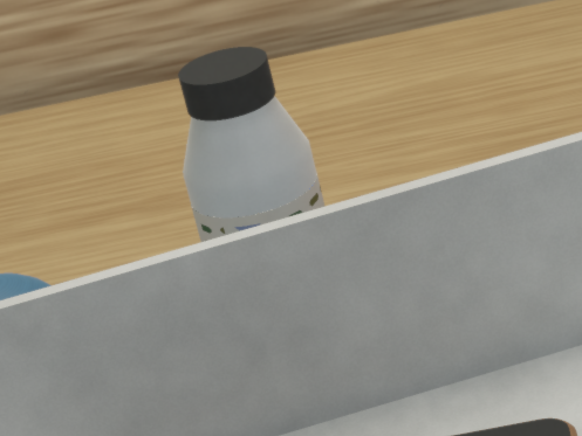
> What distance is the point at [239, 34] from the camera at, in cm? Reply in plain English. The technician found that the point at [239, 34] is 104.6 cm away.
The camera sees the point at [239, 34] at a depth of 104.6 cm.
